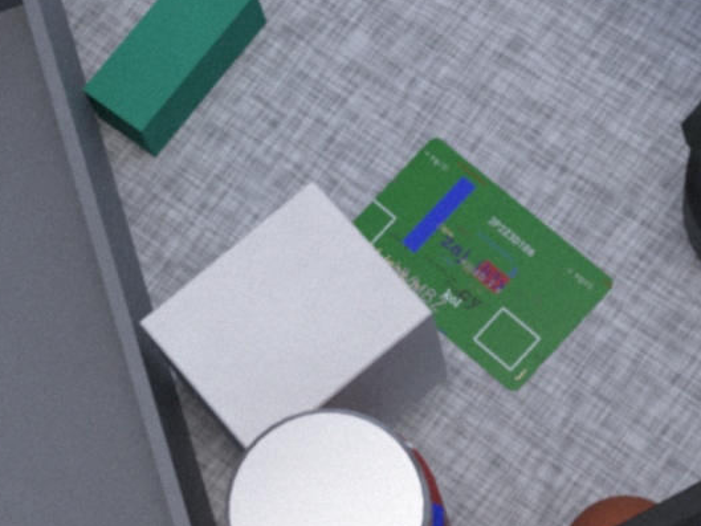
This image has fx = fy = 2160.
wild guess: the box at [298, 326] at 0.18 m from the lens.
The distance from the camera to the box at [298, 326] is 0.688 m.
